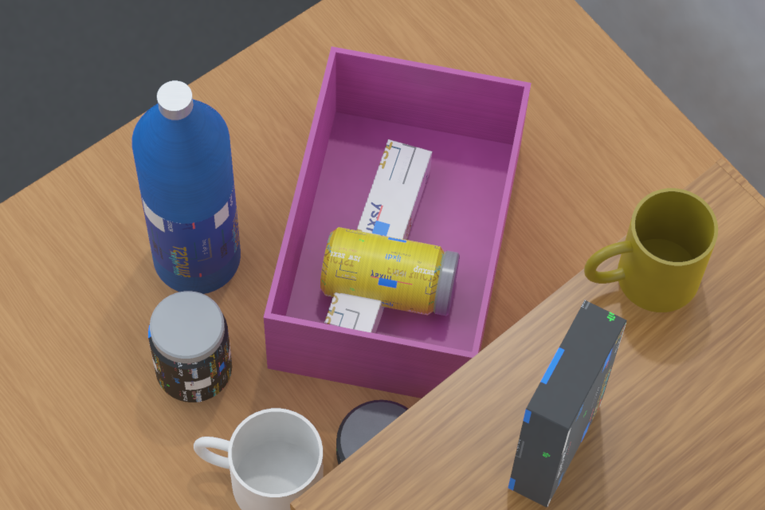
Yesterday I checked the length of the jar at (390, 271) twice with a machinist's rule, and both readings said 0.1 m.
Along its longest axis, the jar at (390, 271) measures 0.1 m.
